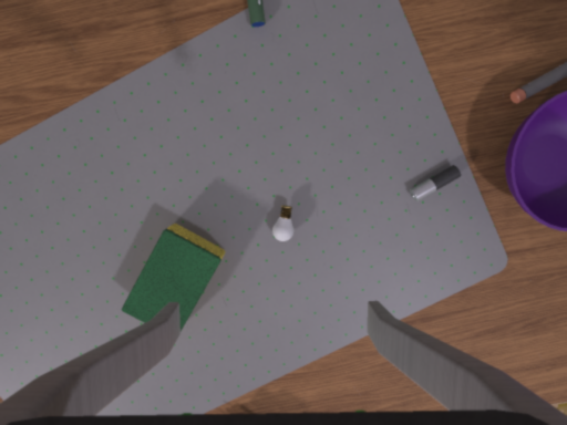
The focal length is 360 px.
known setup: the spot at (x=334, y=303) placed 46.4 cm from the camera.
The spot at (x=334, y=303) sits 46.4 cm from the camera.
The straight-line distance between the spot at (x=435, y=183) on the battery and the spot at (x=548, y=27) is 21.7 cm.
